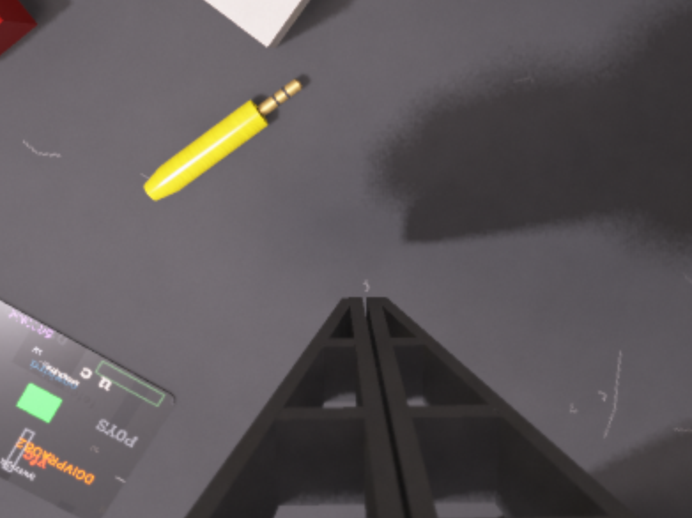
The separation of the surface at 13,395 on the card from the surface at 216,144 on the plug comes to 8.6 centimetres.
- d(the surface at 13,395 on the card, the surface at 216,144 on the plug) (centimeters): 8.6
